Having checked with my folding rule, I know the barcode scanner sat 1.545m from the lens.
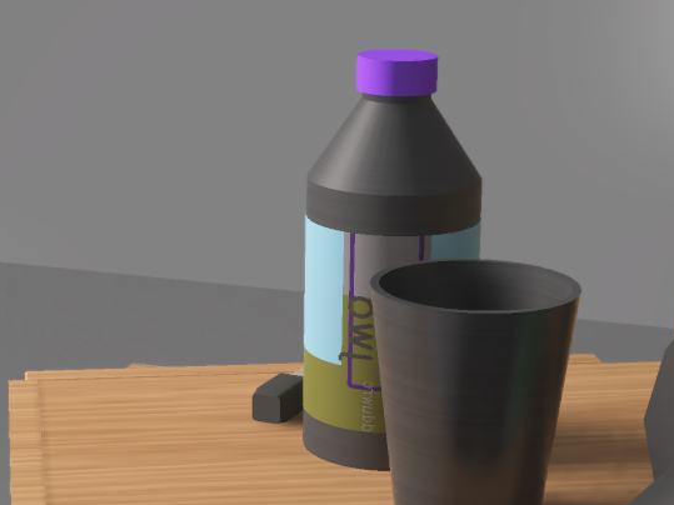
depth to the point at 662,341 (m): 5.358
